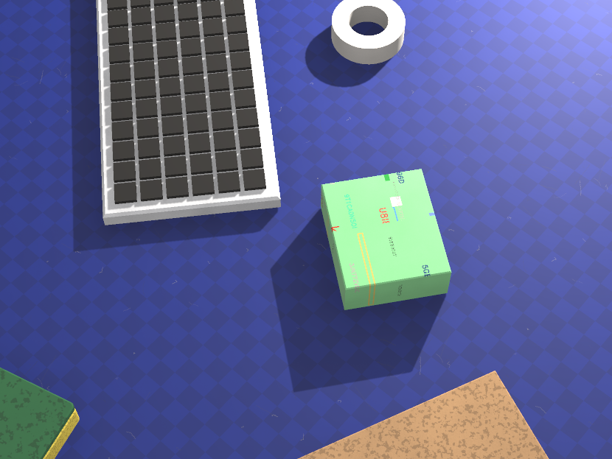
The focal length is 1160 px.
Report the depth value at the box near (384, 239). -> 80.6 centimetres
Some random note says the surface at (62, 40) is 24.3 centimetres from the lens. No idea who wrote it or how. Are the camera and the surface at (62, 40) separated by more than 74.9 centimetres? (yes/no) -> yes
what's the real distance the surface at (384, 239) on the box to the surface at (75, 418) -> 24.2 centimetres
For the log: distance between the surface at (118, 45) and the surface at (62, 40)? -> 5.4 centimetres
